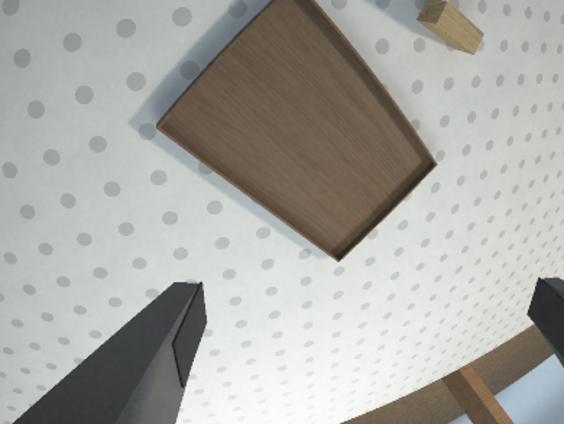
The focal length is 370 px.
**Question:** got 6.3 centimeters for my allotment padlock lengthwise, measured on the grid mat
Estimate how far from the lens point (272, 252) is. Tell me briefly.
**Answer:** Approximately 38.7 centimeters.

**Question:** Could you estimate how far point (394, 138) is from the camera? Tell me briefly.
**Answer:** The camera is 35.5 centimeters from point (394, 138).

